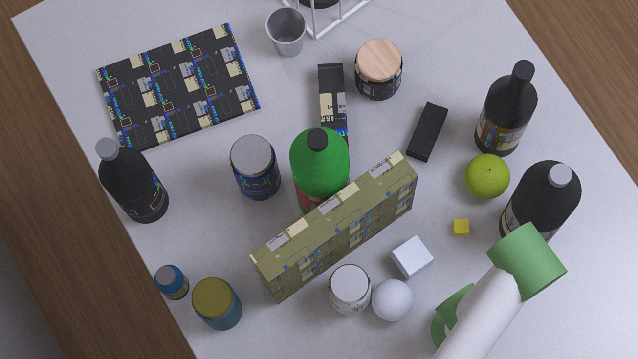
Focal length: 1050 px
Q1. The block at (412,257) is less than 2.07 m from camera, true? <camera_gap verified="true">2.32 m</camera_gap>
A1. nope

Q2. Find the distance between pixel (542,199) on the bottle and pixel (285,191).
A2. 0.65 m

